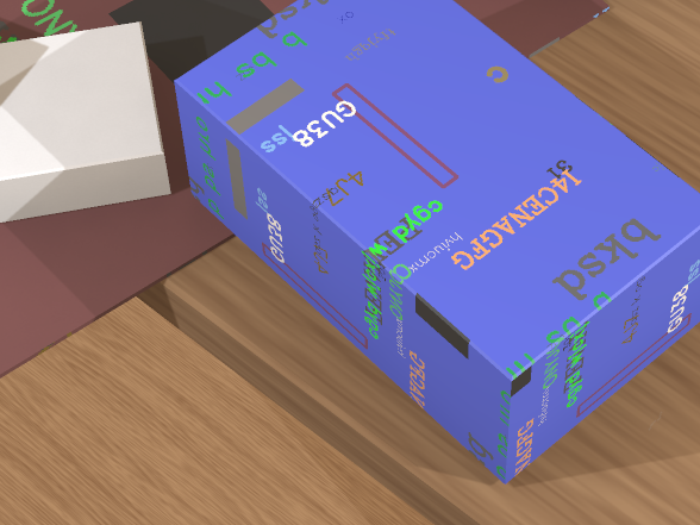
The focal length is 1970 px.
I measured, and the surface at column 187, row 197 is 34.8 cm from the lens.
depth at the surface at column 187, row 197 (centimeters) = 34.8
